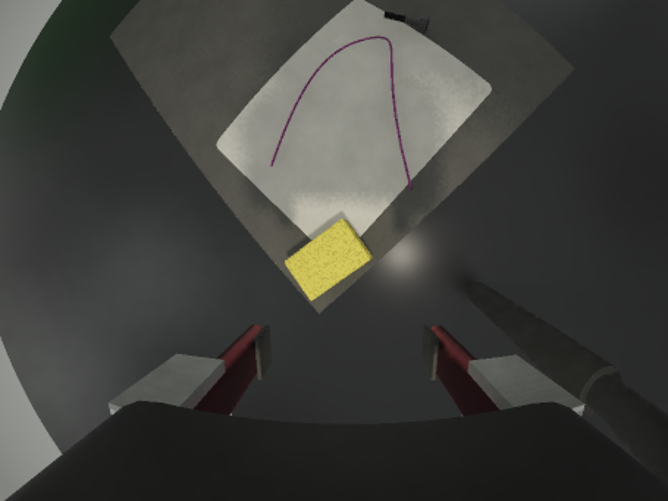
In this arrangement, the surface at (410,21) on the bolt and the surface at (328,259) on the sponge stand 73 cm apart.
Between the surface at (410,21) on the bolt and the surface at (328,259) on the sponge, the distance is 73 cm.
